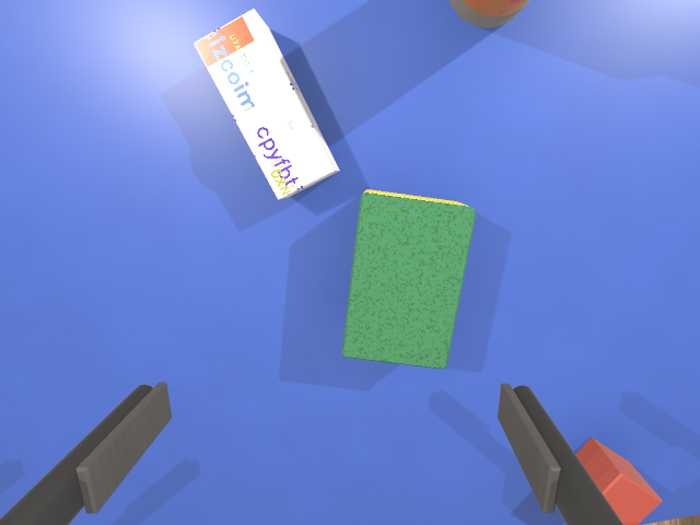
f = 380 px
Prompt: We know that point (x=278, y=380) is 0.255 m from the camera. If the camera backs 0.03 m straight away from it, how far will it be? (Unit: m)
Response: 0.285 m

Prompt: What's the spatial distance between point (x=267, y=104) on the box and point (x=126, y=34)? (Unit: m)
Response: ~0.093 m

